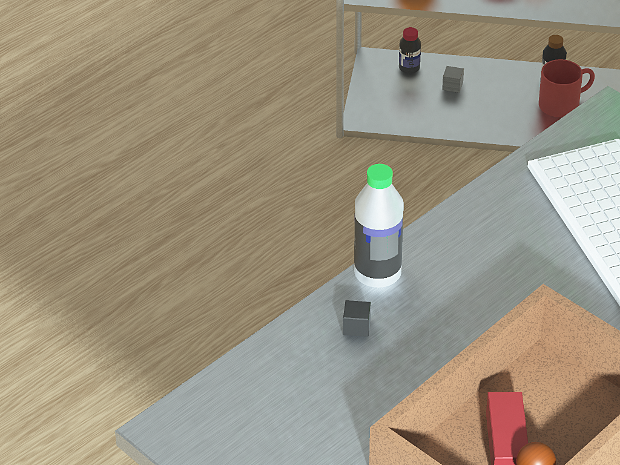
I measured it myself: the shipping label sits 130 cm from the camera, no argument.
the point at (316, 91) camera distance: 407 cm.
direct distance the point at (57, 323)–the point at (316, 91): 82 cm.
